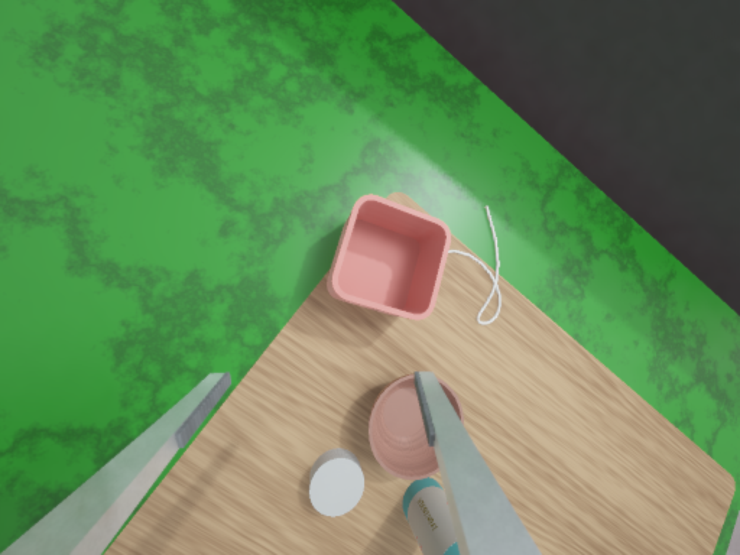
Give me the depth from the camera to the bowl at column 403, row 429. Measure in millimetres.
281

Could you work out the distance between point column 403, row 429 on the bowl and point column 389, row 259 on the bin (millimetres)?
176

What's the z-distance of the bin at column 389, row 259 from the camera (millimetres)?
292

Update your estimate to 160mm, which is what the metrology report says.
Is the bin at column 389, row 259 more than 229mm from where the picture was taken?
nope

